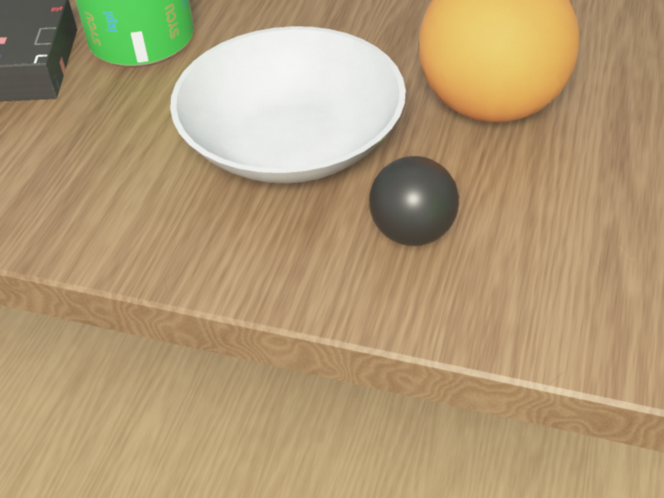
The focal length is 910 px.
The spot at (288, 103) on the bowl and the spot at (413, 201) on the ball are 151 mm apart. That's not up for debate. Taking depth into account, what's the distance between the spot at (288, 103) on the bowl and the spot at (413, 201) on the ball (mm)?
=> 151 mm
